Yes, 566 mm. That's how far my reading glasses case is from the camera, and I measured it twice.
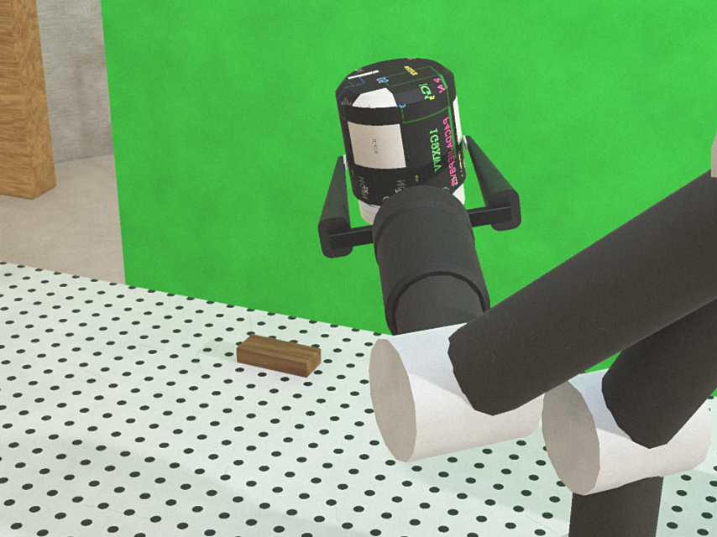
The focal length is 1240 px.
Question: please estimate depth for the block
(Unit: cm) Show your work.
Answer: True size: about 6.1 cm
Opposite edges: (238, 346), (319, 364)
Apparent size = sqrt((319 - 238)^2 + (364 - 346)^2) = 83 px
Depth = focal length * true size / apparent size = 1240 * 6.1 / 83 = 91.1 cm
